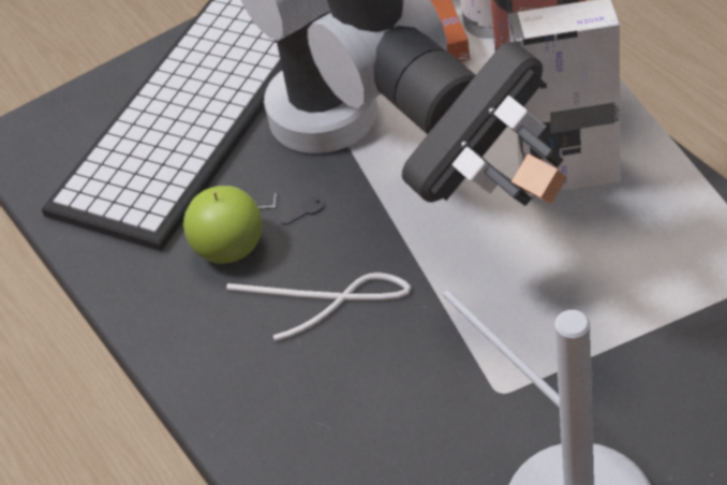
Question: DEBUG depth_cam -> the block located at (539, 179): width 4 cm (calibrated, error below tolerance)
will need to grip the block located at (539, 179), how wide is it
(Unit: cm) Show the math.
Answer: True size = 4.0 cm (your figure)
Answer: 4.0 cm
